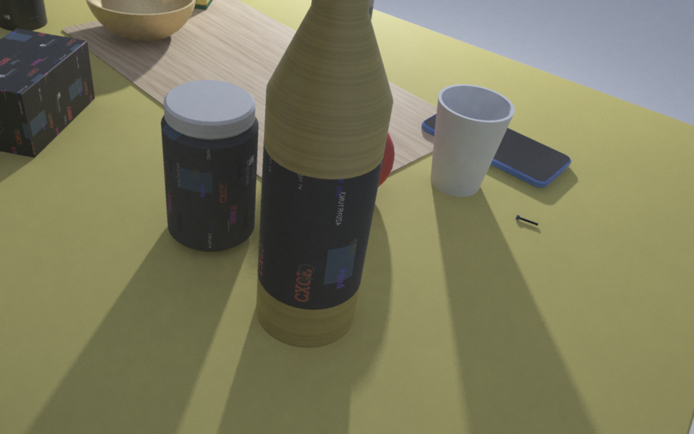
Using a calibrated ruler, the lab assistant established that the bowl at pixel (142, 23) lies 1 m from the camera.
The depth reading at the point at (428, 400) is 0.575 m.
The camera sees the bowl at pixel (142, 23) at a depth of 1 m.
